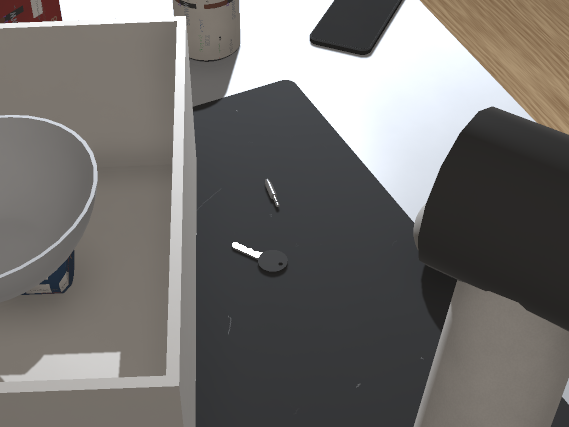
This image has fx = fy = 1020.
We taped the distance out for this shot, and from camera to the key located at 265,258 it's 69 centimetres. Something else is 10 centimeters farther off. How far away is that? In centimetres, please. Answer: It works out to 79 centimeters.
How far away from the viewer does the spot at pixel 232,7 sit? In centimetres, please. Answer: The depth is 83.3 centimeters.
